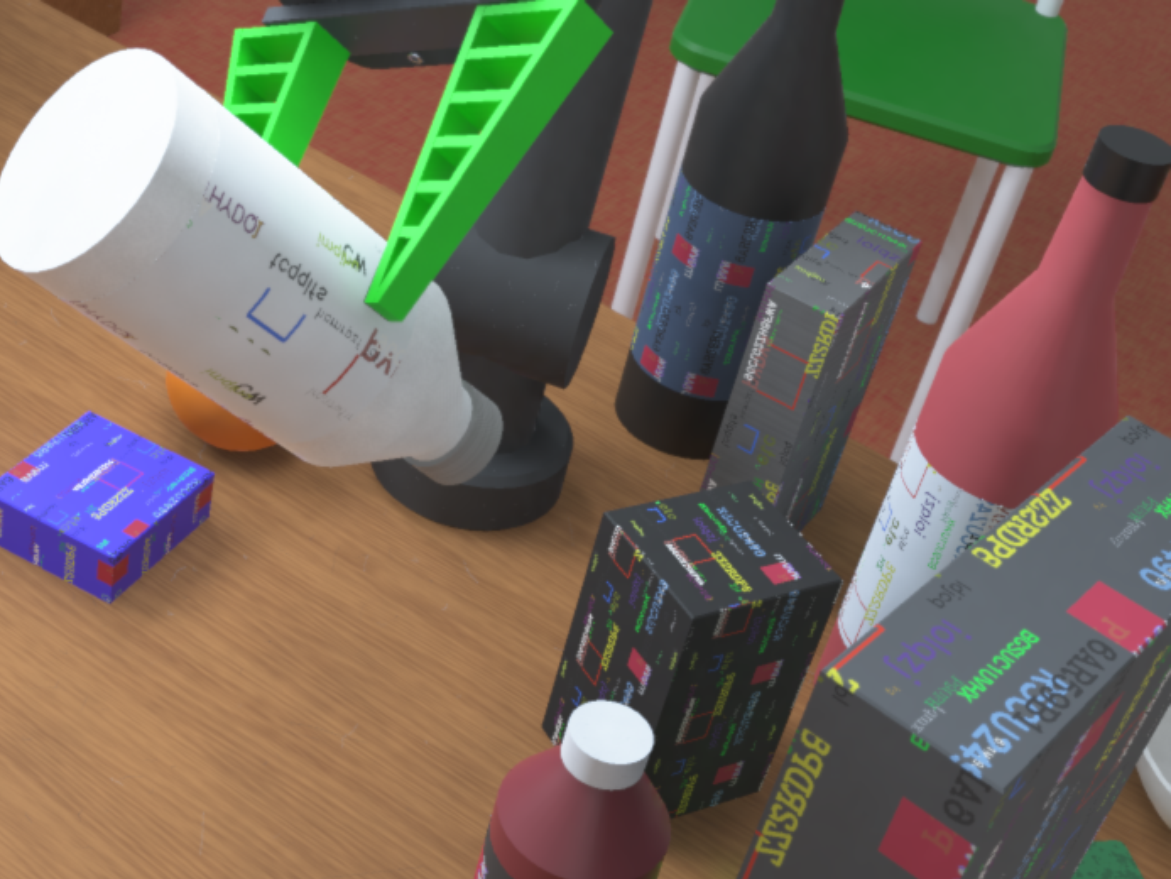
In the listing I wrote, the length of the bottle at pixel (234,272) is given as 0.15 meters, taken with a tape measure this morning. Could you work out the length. 0.15 meters
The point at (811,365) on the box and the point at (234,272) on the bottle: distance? 0.407 meters
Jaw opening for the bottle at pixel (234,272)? 0.056 meters
